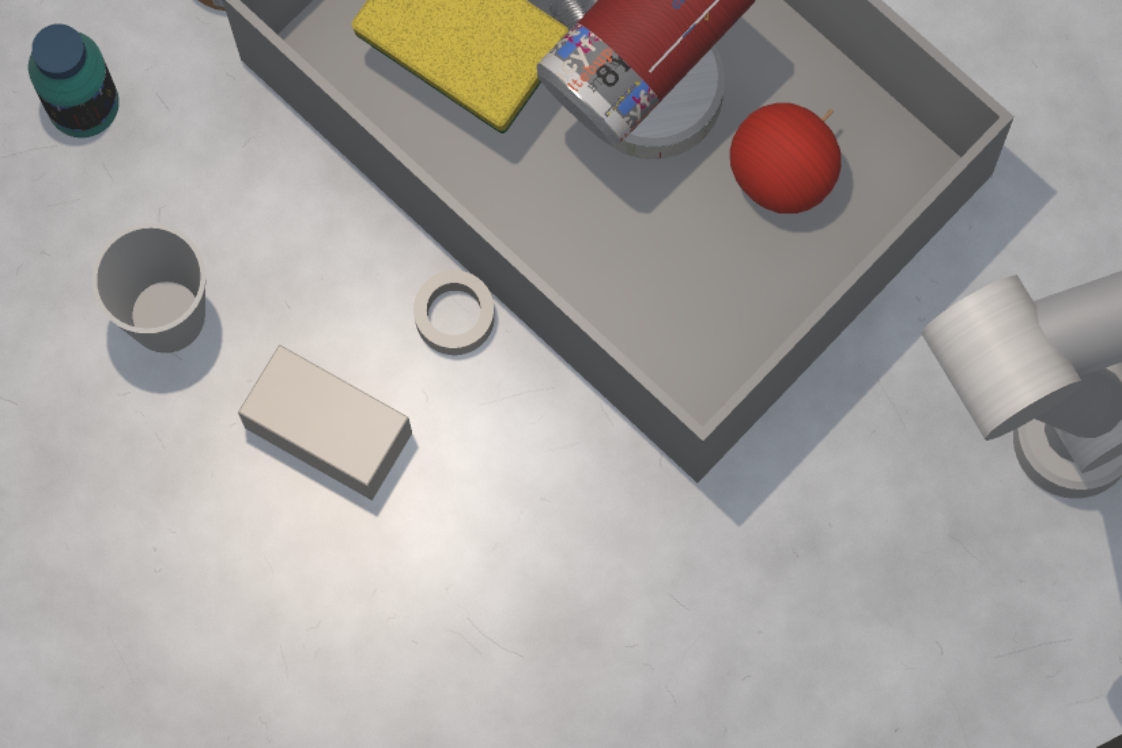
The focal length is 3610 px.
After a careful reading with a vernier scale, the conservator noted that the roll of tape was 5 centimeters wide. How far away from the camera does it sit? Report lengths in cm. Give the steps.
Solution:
Actual size = 5.0 cm (given)
Edge pixels: (414, 312), (494, 312)
Apparent size = 494 - 414 = 80 px
Distance from the camera = focal length × actual size / apparent size = 3610 × 5.0 / 80 = 225.6 cm
